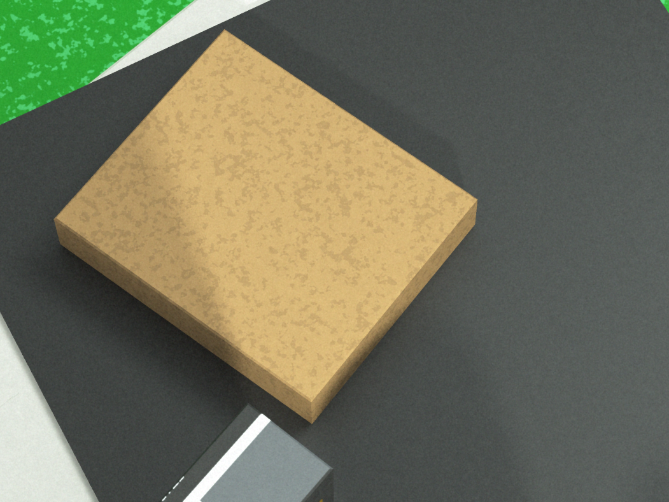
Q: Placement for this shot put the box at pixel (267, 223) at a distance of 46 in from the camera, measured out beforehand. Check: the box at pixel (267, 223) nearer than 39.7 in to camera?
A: no
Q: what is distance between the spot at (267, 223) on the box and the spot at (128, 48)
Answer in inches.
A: Between the spot at (267, 223) on the box and the spot at (128, 48), the distance is 38.7 in.
